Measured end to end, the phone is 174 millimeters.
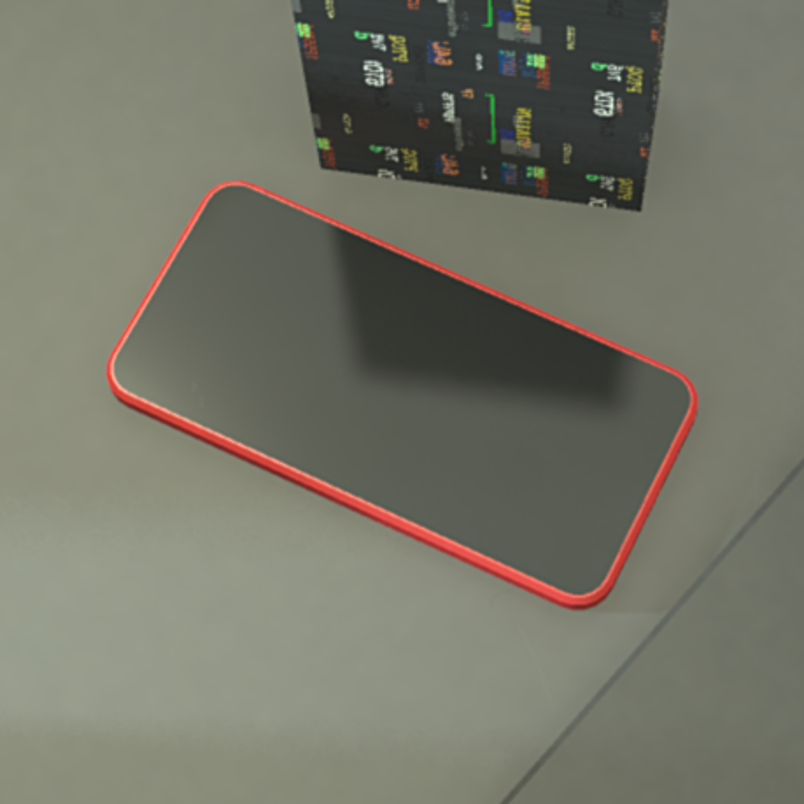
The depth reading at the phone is 739 millimeters.
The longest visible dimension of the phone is 174 millimeters.
